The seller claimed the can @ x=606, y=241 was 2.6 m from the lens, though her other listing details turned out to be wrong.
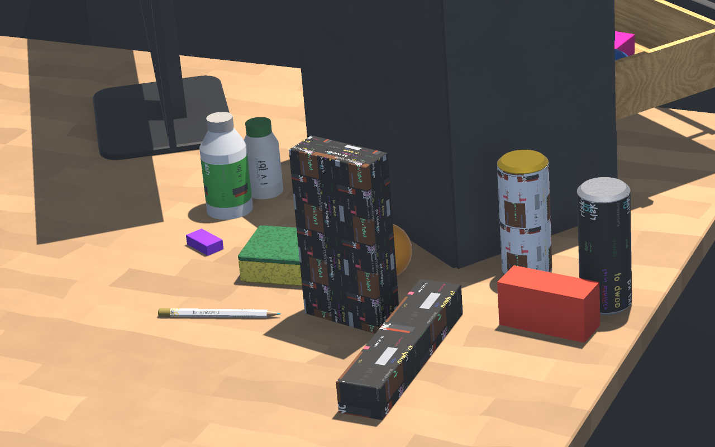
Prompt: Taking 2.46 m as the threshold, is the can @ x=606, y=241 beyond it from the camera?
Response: nope

